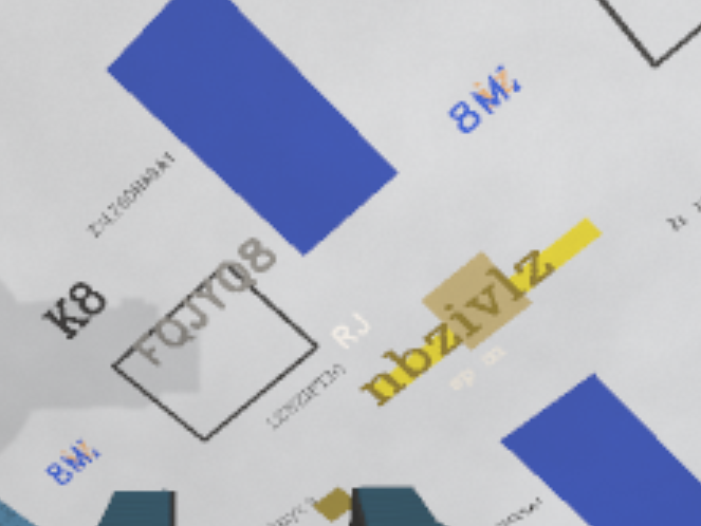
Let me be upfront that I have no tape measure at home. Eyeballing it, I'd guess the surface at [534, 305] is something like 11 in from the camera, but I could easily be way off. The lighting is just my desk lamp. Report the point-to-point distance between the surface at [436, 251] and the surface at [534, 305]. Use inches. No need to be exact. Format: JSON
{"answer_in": 1}
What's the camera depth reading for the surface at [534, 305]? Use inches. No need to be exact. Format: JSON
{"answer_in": 9}
